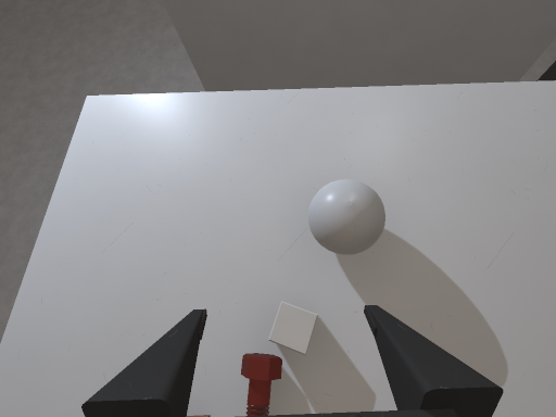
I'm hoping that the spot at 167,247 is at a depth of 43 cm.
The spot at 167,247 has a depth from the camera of 26.4 cm.
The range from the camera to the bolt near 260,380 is 20.1 cm.
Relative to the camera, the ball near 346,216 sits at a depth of 19.8 cm.
